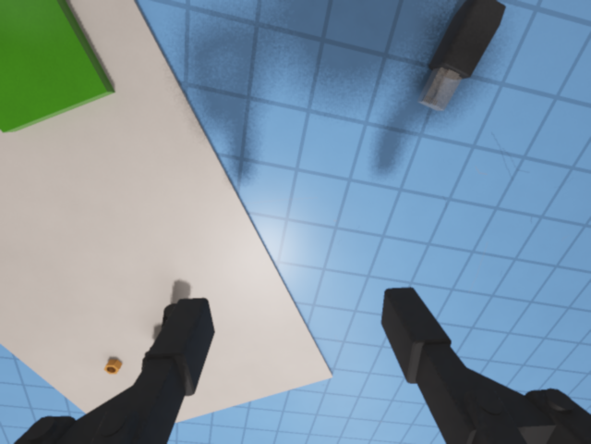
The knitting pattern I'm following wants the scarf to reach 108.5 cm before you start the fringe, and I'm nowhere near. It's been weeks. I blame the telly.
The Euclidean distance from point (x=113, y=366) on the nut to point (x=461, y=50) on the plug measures 28.5 cm.
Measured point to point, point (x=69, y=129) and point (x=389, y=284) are 20.4 cm apart.
